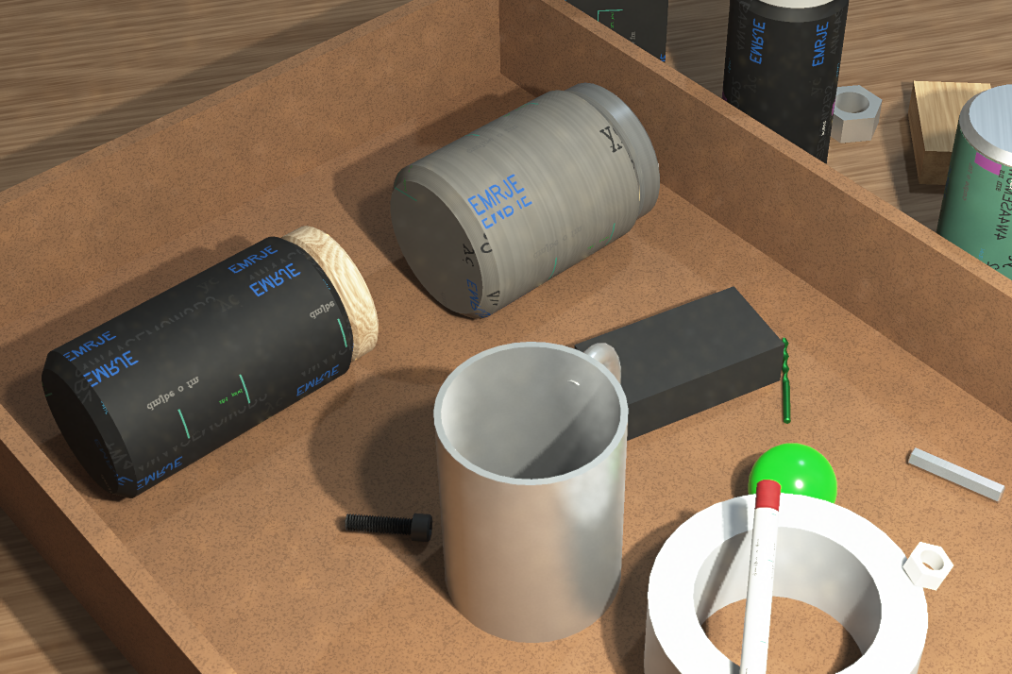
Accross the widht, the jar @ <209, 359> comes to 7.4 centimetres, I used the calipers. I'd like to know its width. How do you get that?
Actual span = 7.4 cm (given)
Answer: 7.4 cm
